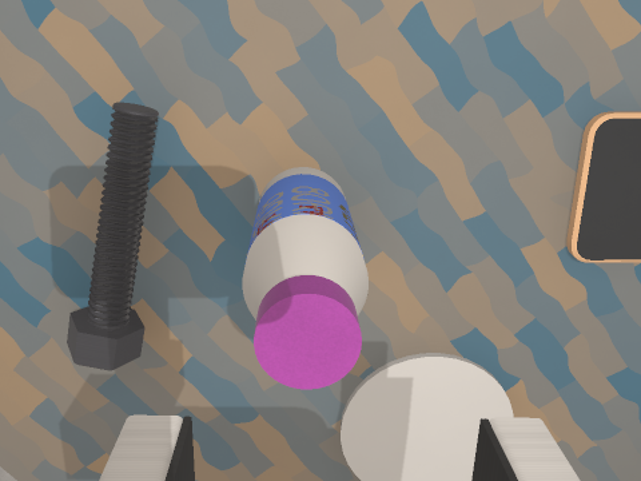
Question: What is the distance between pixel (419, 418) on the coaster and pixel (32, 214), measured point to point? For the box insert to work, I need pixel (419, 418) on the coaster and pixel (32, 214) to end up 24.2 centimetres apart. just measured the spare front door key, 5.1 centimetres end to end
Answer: 22.6 centimetres

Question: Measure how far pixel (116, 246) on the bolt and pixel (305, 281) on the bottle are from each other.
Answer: 13.1 centimetres

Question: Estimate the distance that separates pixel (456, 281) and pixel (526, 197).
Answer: 5.4 centimetres

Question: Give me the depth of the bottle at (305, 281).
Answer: 16.5 centimetres

